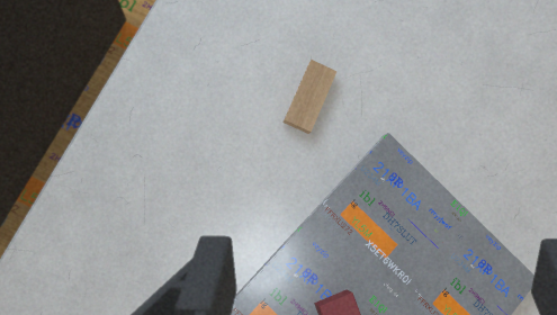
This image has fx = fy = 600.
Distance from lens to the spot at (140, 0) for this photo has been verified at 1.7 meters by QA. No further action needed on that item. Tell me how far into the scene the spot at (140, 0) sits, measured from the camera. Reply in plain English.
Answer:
That's 1.7 meters.
